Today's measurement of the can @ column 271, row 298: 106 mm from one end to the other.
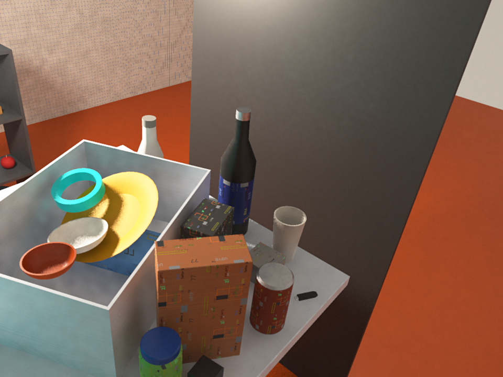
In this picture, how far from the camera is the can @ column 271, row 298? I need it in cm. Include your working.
Real size ~ 10.6 cm (your figure)
Endpoints: (265, 334), (277, 263)
Size in the image = sqrt((277 - 265)**2 + (334 - 263)**2) = 72 px
Focal length ~ 430 px
Depth = focal length * real size / size in the image = 430 * 10.6 / 72 = 63.3 cm
